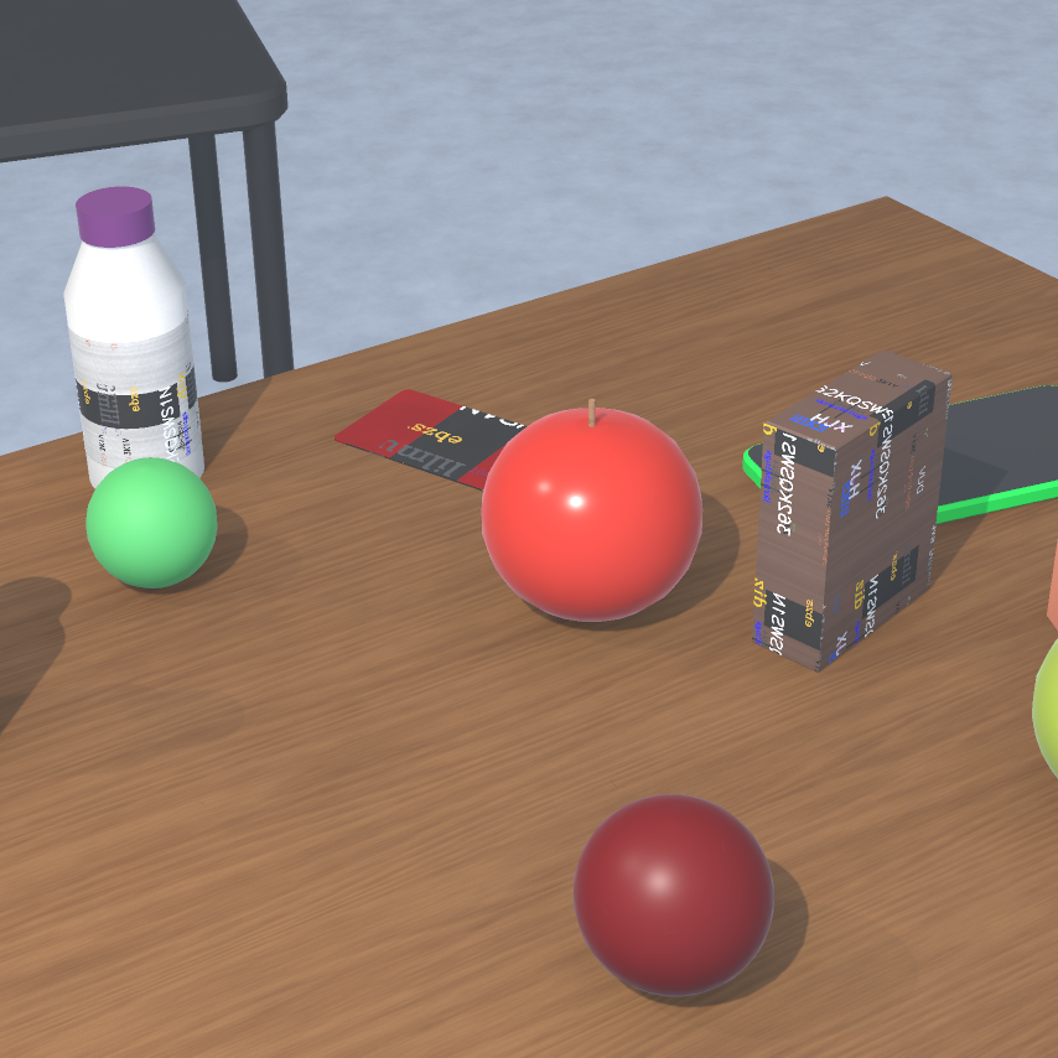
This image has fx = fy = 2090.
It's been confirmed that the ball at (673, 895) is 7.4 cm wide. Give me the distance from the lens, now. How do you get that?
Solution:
Real size ~ 7.4 cm (your figure)
Edge pixels: (574, 895), (773, 895)
Size in the image = 773 - 574 = 199 px
Depth = focal length * real size / size in the image = 2090 * 7.4 / 199 = 77.7 cm
